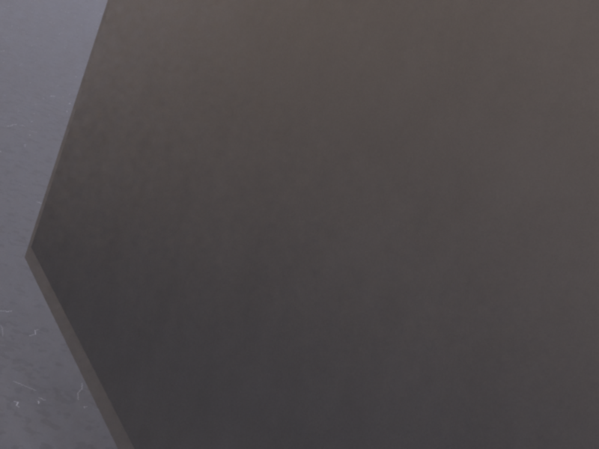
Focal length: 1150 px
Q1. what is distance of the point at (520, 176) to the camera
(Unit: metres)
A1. about 0.33 m

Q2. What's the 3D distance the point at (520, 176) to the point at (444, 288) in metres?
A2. about 0.04 m

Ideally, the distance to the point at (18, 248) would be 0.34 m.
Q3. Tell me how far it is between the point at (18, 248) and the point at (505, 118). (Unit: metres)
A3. about 0.75 m

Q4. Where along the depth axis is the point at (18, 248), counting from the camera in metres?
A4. about 1.02 m

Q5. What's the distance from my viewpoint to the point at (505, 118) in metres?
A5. about 0.34 m

